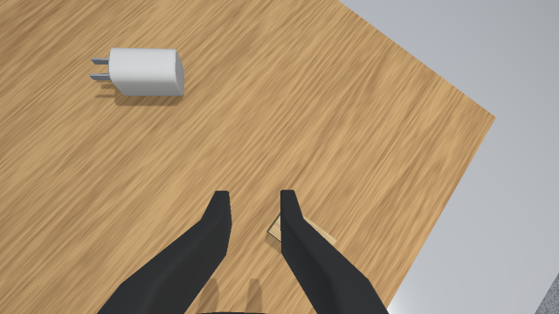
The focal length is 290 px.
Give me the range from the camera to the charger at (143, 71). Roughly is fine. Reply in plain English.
Its depth is about 8 inches.
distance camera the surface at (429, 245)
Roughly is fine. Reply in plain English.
9 inches.
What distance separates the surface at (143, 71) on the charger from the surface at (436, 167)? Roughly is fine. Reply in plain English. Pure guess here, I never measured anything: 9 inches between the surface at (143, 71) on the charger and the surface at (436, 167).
approx 10 inches
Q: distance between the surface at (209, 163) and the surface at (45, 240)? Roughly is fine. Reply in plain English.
Around 5 inches.
